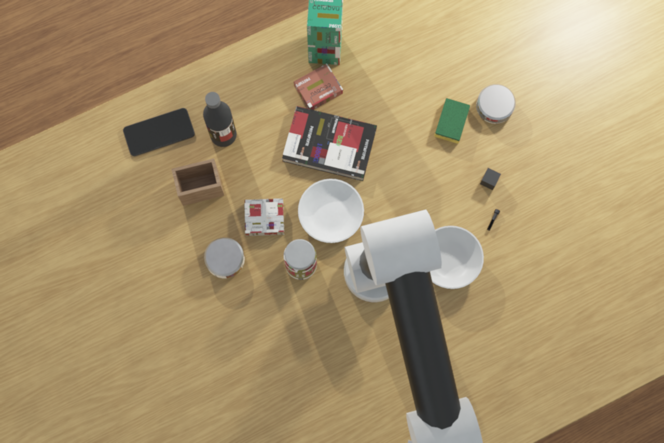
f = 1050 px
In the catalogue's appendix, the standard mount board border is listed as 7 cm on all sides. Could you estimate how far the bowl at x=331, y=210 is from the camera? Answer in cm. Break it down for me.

Real size ≈ 14.2 cm
Endpoints: (298, 210), (363, 210)
Apparent size = 363 − 298 = 65 px
Distance from the camera = focal length × real size / apparent size = 1050 × 14.2 / 65 = 229.4 cm
